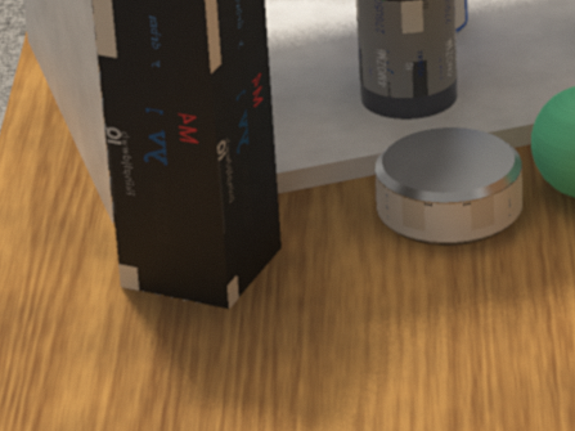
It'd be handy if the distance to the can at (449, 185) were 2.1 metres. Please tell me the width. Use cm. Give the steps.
Depth ≈ 152.9 cm
Opposite edges: (376, 186), (521, 186)
Size in the image = 521 - 376 = 145 px
Focal length ≈ 2670 px
Actual size = depth · size in the image / focal length = 152.9 · 145 / 2670 = 8.3 cm
